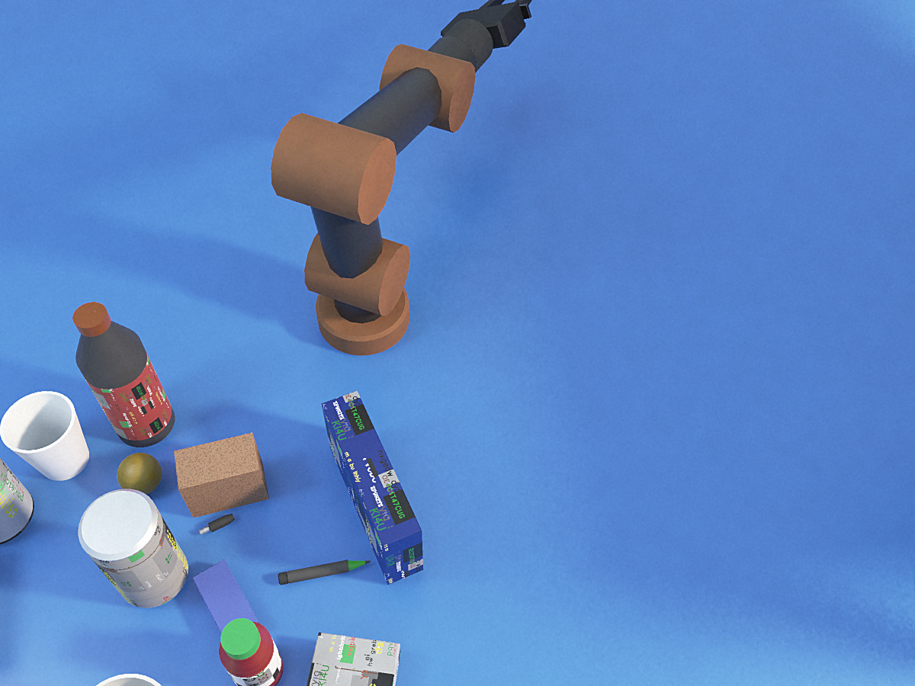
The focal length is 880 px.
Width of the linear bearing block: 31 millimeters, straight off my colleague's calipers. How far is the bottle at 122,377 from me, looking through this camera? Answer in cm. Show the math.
True size ≈ 6.0 cm
Opposite edges: (90, 388), (149, 359)
Size in the image = sqrt((149 - 90)^2 + (388 - 359)^2) = 66 px
Distance = focal length * true size / size in the image = 880 * 6.0 / 66 = 80.0 cm
